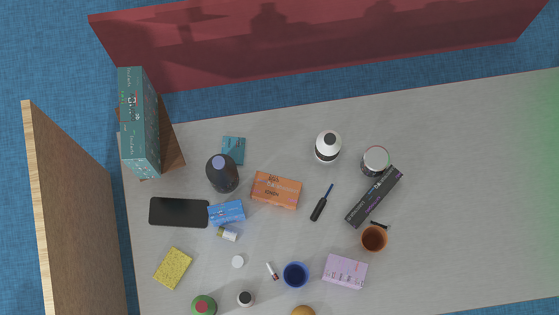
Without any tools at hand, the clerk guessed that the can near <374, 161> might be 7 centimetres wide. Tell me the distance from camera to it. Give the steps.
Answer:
Actual size ≈ 6.4 cm
Opposite edges: (364, 154), (385, 168)
Size in pixels = √((385 - 364)² + (168 - 154)²) = 25 px
Focal length ≈ 1100 px
Distance = focal length · actual size / size in pixels = 1100 · 6.4 / 25 = 281.6 cm
